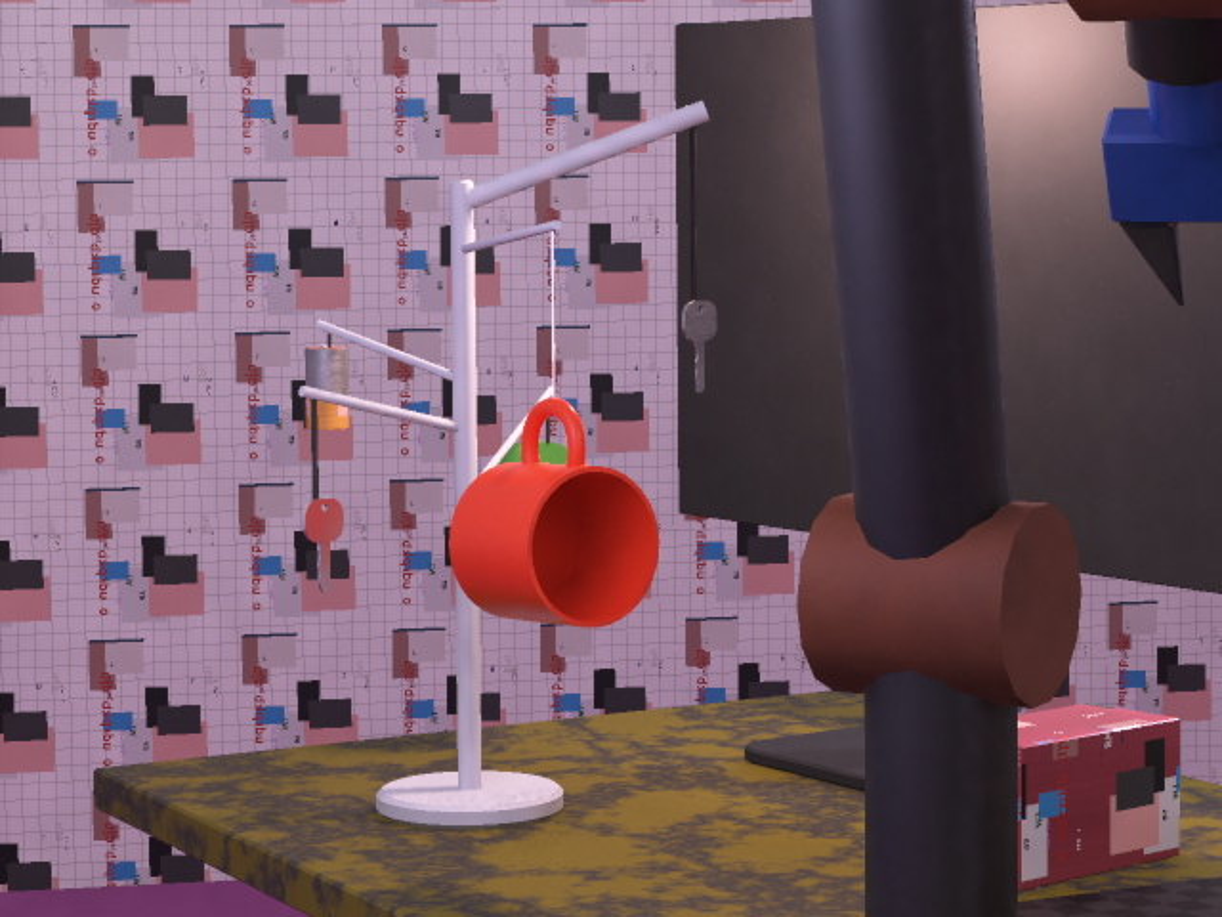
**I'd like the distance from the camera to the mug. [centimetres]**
184 cm.

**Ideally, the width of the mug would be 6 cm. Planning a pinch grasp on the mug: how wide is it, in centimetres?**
11 cm.

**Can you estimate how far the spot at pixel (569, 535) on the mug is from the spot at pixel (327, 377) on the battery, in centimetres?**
24 cm.

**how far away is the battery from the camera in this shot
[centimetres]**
200 cm.

